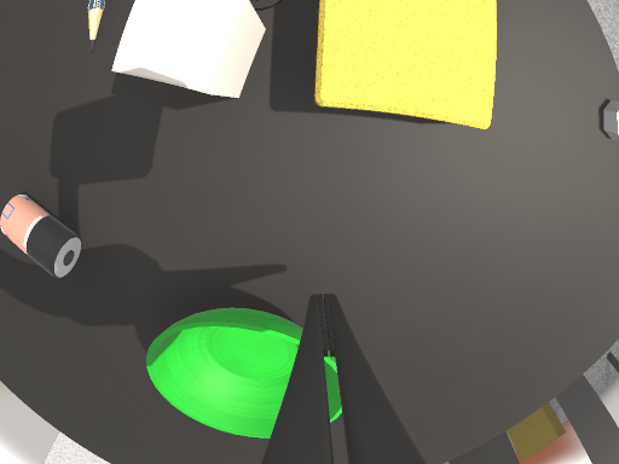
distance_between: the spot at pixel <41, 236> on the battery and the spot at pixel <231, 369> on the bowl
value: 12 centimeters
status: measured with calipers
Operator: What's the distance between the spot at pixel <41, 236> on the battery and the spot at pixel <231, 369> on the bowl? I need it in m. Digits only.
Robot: 0.12
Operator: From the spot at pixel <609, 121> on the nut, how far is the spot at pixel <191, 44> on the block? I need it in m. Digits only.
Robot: 0.186
